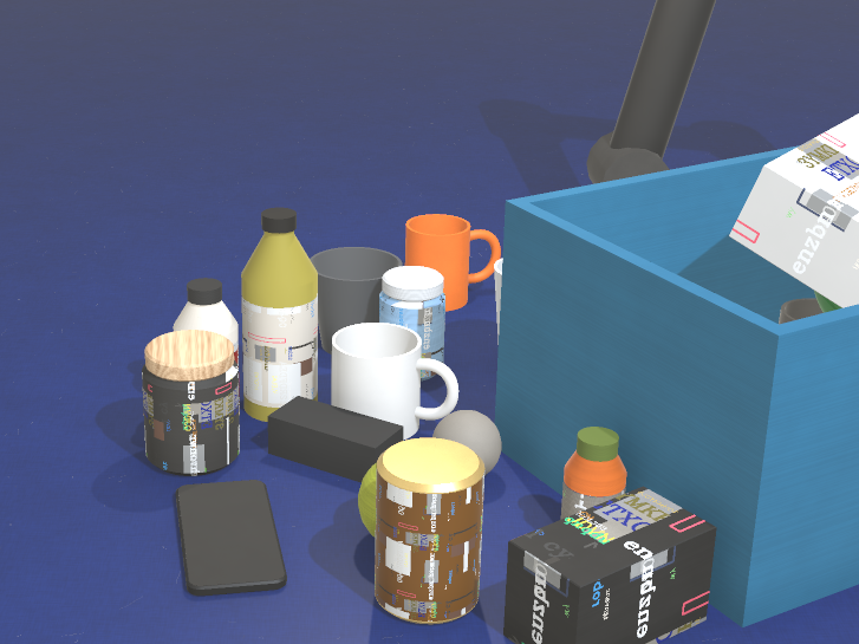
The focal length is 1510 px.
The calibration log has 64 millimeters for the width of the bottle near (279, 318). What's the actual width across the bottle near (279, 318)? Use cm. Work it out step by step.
Actual span = 6.4 cm (given)
Answer: 6.4 cm
